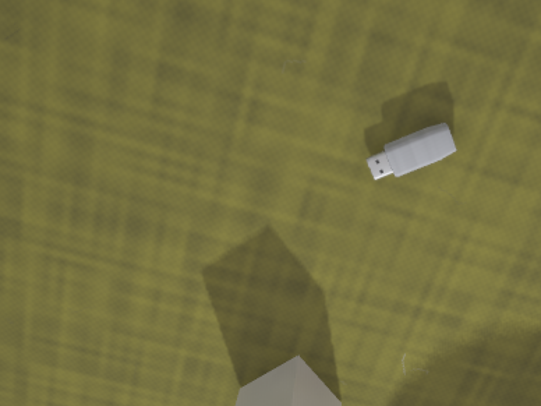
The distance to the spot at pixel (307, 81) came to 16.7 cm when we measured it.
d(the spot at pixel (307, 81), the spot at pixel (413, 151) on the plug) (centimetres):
4.1
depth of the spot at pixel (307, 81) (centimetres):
16.7
